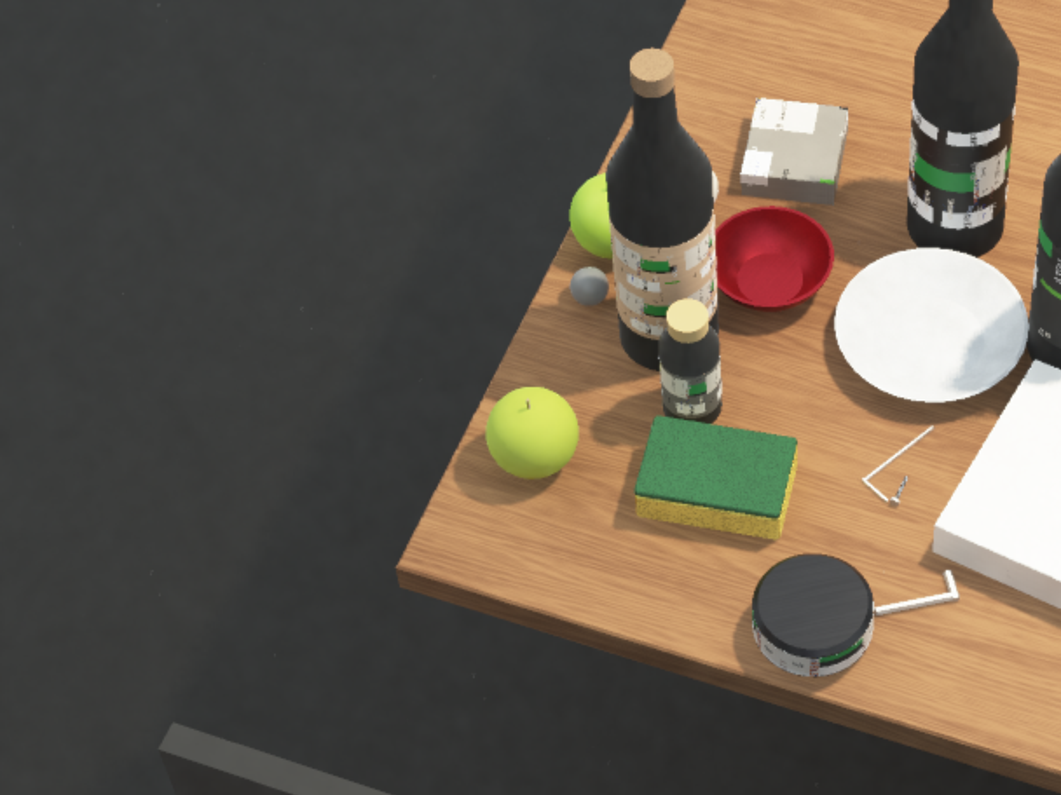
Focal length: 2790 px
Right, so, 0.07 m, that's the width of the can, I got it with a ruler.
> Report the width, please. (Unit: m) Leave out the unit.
0.07
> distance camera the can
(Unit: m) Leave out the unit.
1.62
